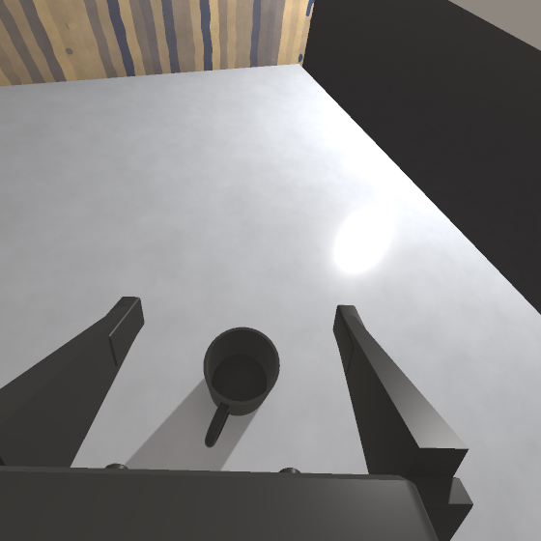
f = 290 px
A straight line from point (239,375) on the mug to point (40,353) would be 9.4 inches long.
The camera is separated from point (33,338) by 13.7 inches.
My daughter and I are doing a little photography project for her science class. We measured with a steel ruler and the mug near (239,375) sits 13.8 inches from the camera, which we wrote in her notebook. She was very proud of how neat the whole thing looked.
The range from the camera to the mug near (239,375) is 13.8 inches.
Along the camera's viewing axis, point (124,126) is 23.1 inches out.
